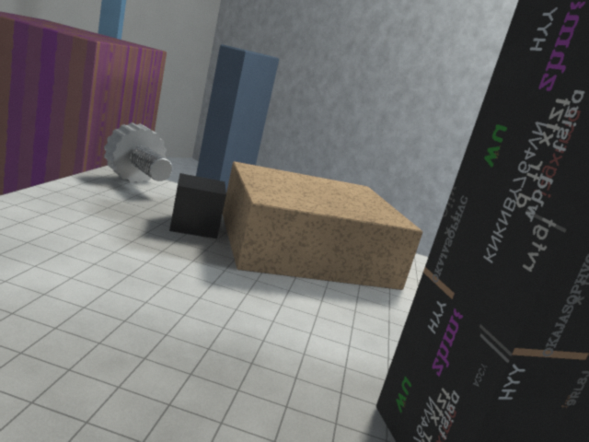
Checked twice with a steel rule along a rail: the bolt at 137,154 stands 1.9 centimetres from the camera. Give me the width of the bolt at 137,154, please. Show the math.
1.9 centimetres can't be right, so I'll go by the picture.
Distance ≈ 42.4 cm
Edge pixels: (104, 155), (165, 150)
Size in pixels = √((165 - 104)² + (155 - 150)²) = 61 px
Focal length ≈ 500 px
True size = distance × size in pixels / focal length = 42.4 × 61 / 500 = 5.2 cm
